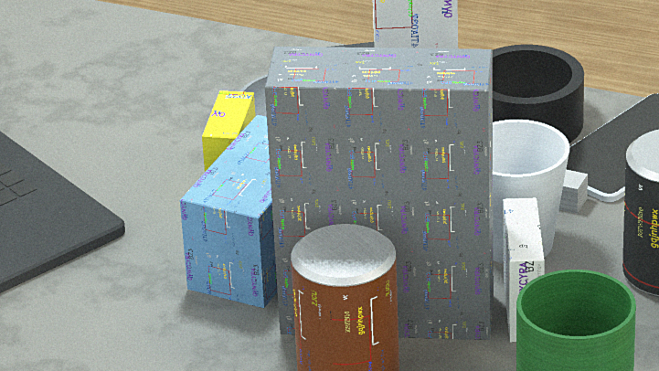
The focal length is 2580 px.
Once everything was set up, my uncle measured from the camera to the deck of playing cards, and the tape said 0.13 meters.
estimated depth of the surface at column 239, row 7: 4.2 meters.
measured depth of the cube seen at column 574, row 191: 2 meters.
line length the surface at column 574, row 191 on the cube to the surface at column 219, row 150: 0.3 meters.
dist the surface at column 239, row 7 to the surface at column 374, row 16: 2.2 meters.
